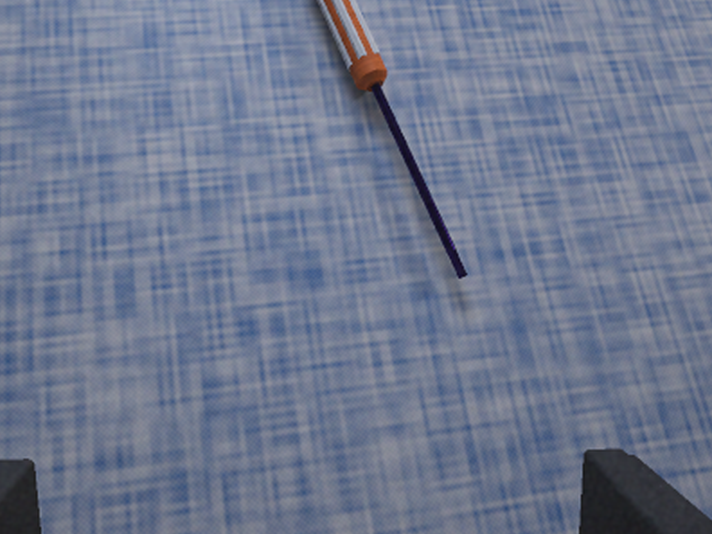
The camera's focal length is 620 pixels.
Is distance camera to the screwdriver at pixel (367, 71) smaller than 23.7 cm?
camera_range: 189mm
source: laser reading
yes

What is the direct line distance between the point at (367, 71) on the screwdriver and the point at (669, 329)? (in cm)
Measured point to point, the point at (367, 71) on the screwdriver and the point at (669, 329) are 11.9 cm apart.

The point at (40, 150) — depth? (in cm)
The camera sees the point at (40, 150) at a depth of 17.2 cm.

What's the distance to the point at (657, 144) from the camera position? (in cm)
Along the camera's viewing axis, the point at (657, 144) is 21.5 cm out.

